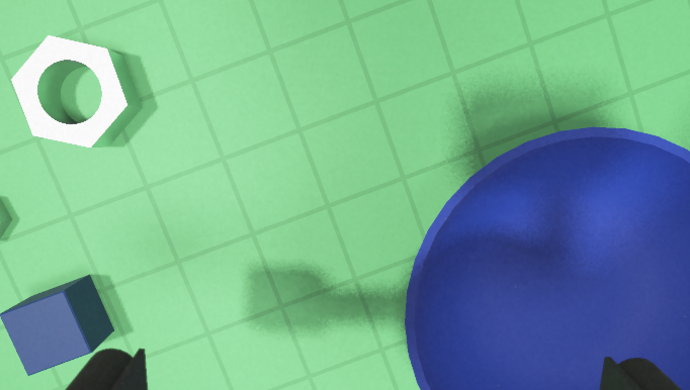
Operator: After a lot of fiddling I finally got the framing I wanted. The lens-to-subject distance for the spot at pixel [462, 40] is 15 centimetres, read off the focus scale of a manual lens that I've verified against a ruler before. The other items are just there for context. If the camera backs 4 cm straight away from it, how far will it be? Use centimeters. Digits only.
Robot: 19
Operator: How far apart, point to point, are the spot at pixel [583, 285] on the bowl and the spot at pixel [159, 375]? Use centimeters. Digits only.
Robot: 11.9
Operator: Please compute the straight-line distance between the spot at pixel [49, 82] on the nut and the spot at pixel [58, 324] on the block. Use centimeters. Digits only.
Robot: 5.9
